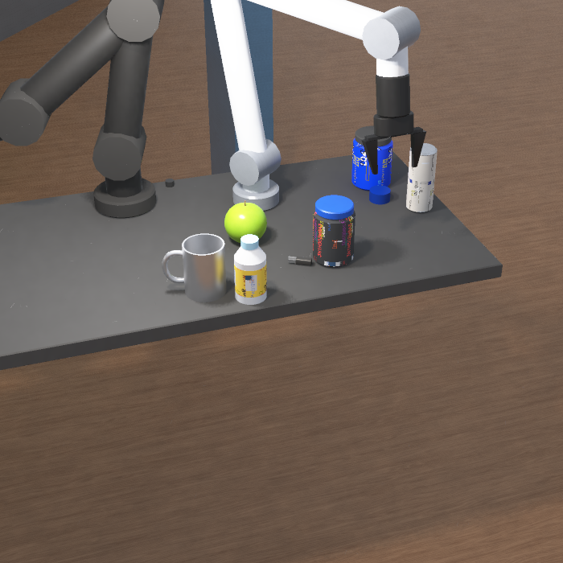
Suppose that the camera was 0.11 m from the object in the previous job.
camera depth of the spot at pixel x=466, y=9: 5.82 m
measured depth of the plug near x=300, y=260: 1.78 m
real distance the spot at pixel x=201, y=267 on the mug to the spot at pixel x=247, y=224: 0.19 m
